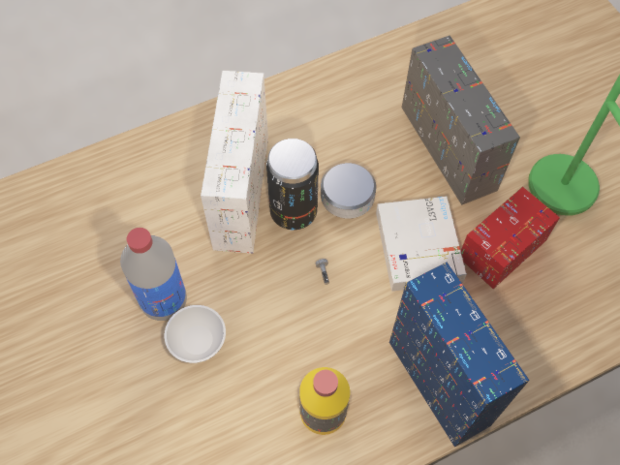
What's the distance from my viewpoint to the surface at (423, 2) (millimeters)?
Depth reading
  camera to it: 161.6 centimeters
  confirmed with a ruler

1616 mm

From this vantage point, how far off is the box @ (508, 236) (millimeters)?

about 790 mm

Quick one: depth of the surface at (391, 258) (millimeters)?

about 812 mm

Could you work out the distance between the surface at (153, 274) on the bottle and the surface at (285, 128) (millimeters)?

about 282 mm

